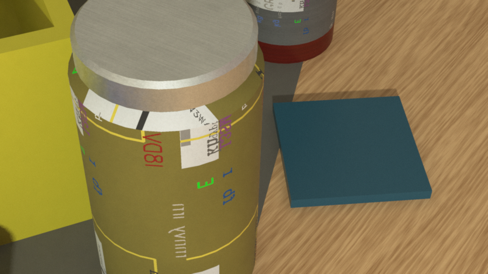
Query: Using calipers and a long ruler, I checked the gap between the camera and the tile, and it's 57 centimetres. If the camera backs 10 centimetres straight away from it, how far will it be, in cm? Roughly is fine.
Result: It works out to 67 centimetres.
